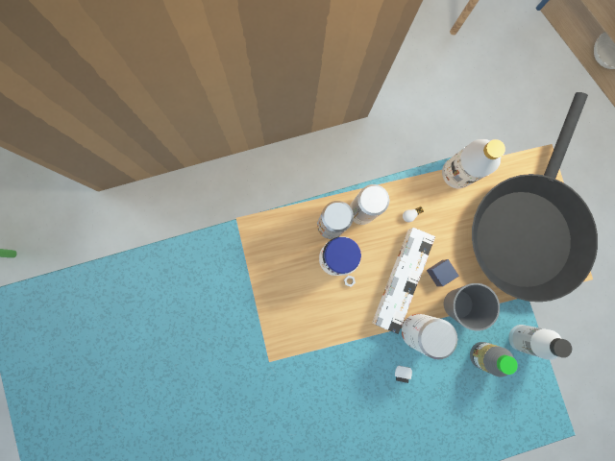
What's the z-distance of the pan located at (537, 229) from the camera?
around 35.4 inches
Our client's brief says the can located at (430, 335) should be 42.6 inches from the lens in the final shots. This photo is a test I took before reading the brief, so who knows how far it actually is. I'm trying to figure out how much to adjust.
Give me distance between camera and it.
around 29.6 inches
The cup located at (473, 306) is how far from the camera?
around 34.5 inches
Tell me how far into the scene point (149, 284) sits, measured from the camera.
around 34.1 inches
